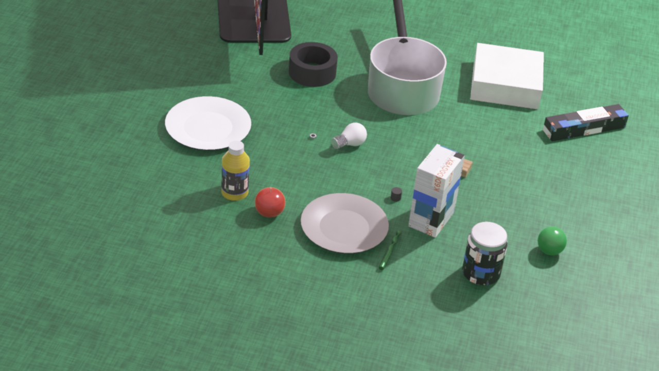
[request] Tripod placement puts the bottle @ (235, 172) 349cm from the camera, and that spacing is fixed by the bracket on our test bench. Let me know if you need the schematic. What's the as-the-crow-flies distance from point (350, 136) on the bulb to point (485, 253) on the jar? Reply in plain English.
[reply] Straight line: 65cm.
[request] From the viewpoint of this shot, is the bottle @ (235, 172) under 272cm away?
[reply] No
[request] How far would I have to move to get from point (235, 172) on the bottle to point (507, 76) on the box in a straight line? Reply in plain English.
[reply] It comes to 101cm.
